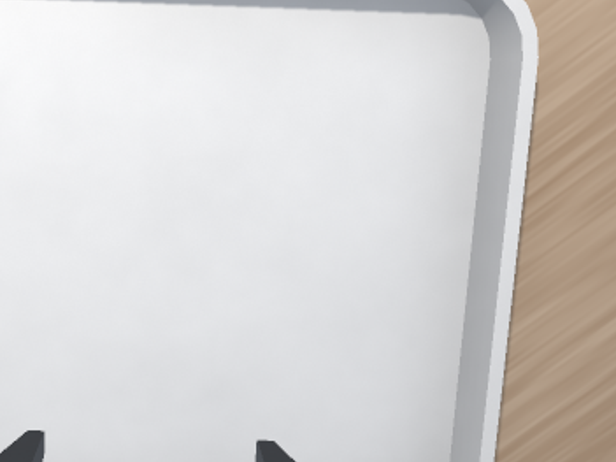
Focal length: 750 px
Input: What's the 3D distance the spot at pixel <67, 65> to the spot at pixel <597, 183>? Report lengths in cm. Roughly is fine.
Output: 24 cm
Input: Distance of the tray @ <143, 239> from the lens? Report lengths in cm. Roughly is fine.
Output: 33 cm
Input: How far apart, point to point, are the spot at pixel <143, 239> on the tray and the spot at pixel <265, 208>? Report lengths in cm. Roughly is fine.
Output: 6 cm
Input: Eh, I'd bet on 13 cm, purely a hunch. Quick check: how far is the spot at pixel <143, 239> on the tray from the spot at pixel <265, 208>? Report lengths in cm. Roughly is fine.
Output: 6 cm
